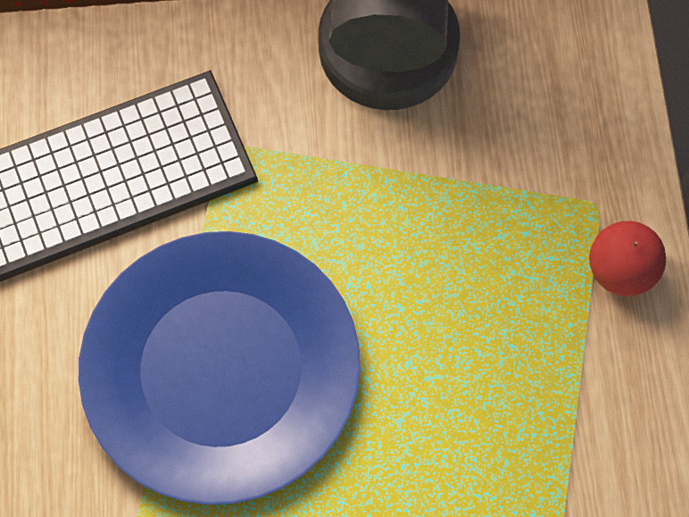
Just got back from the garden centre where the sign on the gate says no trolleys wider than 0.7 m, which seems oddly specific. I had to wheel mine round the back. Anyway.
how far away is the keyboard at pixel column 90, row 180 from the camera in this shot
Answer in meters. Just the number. 1.33
